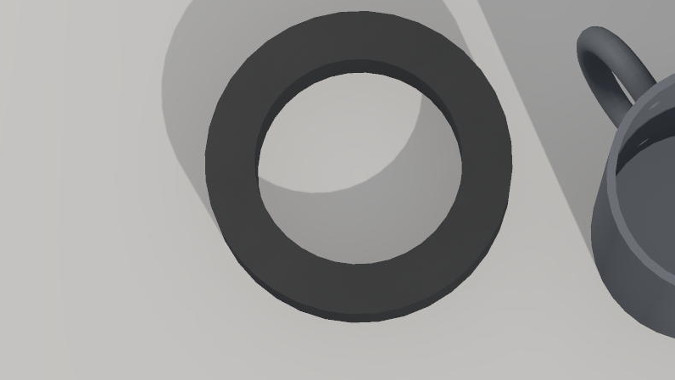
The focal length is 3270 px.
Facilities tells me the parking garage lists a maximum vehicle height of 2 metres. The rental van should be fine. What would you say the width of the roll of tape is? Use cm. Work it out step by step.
Distance from the camera ≈ 119.1 cm
Opposite edges: (205, 167), (511, 167)
Apparent size = 511 - 205 = 306 px
Physical size = distance from the camera * apparent size / focal length = 119.1 * 306 / 3270 = 11.1 cm
